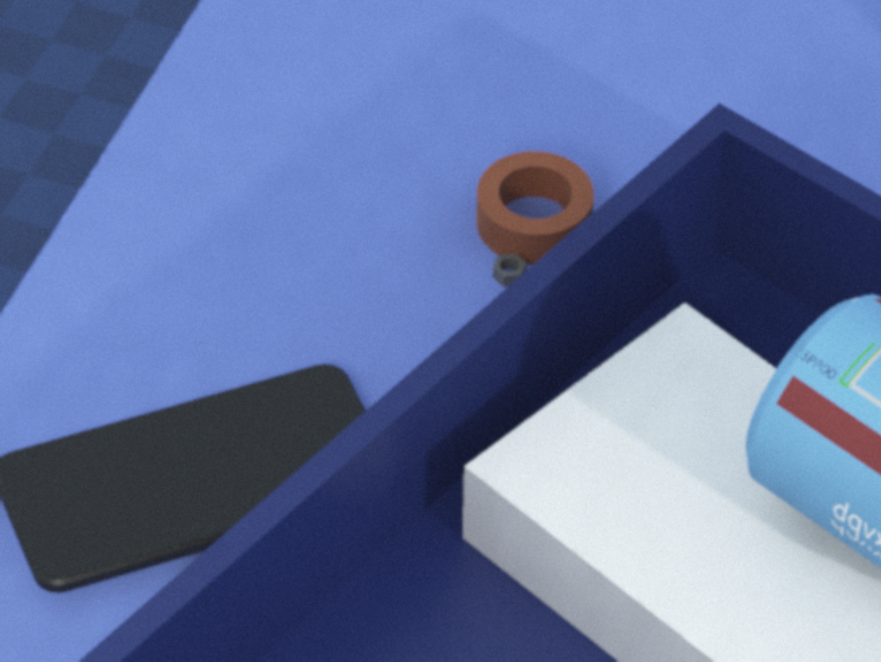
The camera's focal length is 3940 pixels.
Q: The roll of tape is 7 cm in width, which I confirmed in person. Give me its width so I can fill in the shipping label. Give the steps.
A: Real size ≈ 7.0 cm (from the question)
No estimate is needed, so the answer is 7.0 cm.
